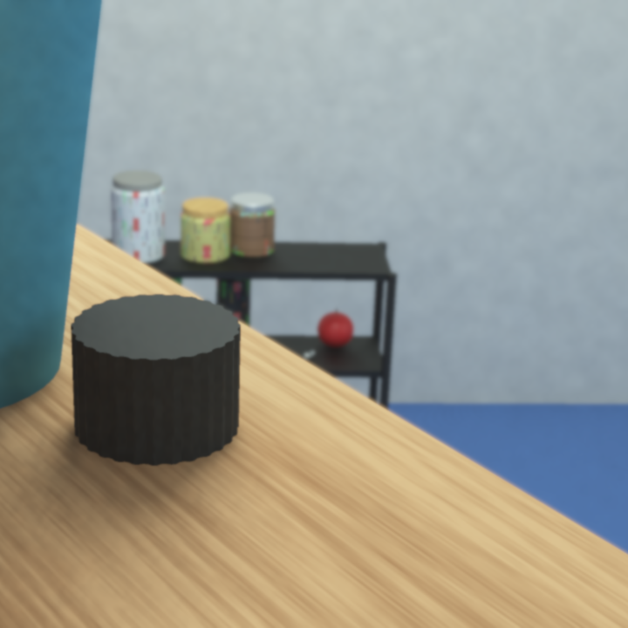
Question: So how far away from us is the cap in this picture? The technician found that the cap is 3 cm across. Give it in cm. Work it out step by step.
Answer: Physical size ≈ 3.0 cm (from the question)
Opposite edges: (72, 379), (239, 379)
Size in pixels = 239 − 72 = 167 px
Focal length ≈ 1340 px
Distance = focal length × physical size ÷ size in pixels = 1340 × 3.0 ÷ 167 = 24.1 cm
